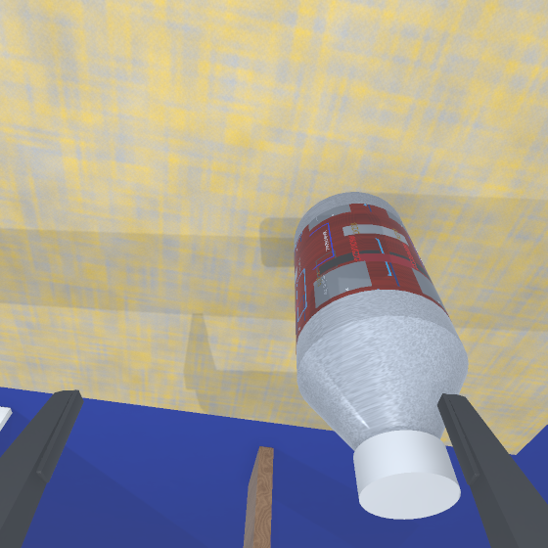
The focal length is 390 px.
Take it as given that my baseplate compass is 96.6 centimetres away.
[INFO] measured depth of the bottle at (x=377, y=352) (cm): 13.2
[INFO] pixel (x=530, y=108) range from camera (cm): 19.1
